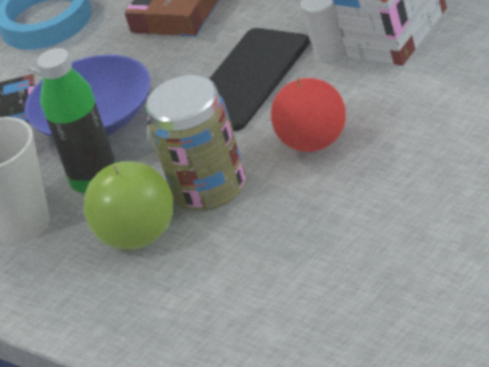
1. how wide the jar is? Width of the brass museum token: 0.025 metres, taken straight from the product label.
0.07 metres.
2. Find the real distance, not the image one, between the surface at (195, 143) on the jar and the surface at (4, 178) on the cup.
0.18 metres.
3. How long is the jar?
0.13 metres.
